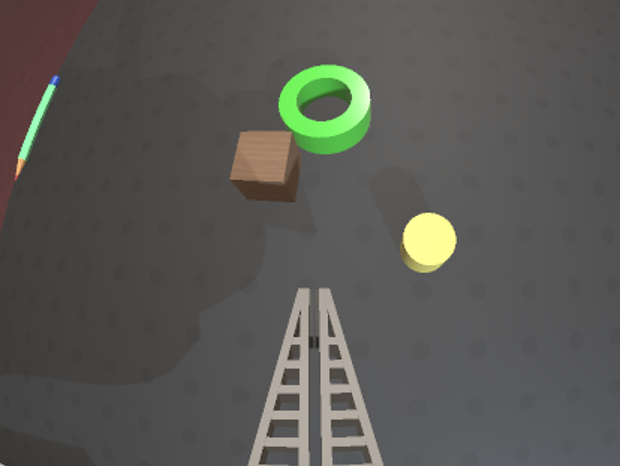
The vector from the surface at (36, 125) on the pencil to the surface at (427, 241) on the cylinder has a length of 34.8 centimeters.
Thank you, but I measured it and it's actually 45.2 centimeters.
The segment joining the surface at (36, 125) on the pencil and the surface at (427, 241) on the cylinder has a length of 45.2 centimeters.
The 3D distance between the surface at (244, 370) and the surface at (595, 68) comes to 41.8 centimeters.
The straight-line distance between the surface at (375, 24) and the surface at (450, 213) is 19.8 centimeters.
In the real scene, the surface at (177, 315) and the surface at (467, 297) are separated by 20.6 centimeters, point to point.
